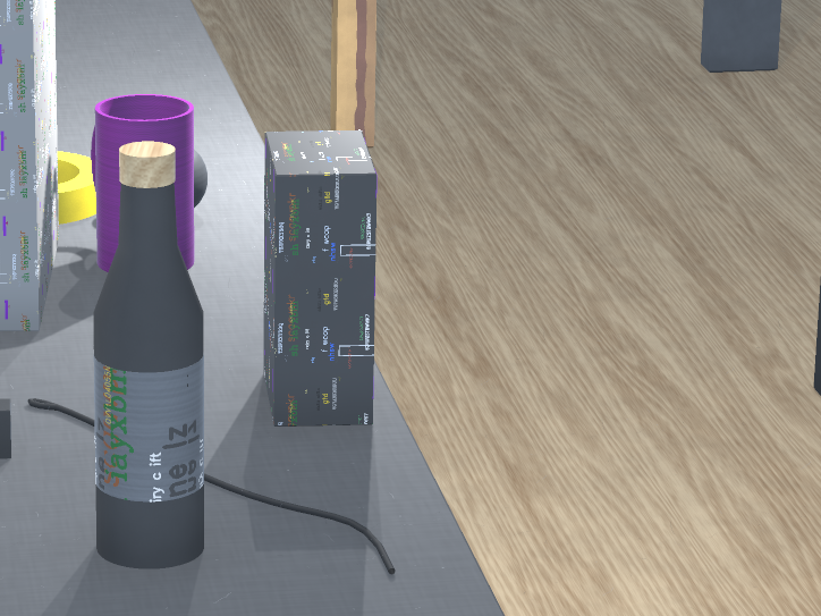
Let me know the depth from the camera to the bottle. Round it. 1.7m
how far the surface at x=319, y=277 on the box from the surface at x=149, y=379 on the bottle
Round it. 0.2m
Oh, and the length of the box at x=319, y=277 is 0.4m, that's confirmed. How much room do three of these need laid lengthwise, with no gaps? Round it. 1.2m
